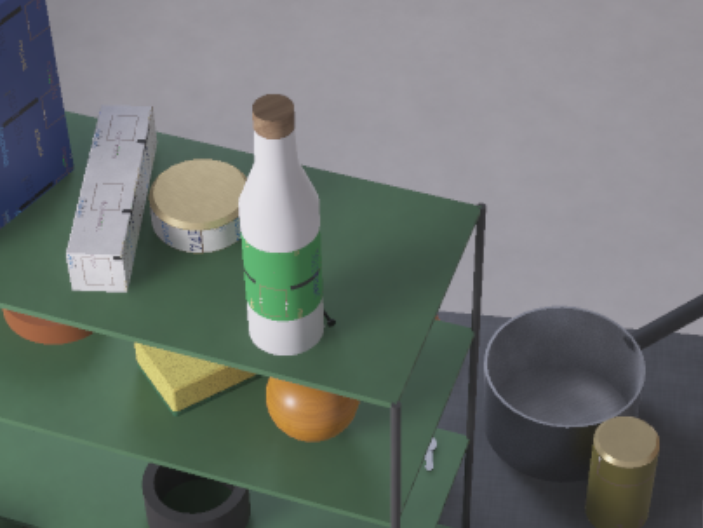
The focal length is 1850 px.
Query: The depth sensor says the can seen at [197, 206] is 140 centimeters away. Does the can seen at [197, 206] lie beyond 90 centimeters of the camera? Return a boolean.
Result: true
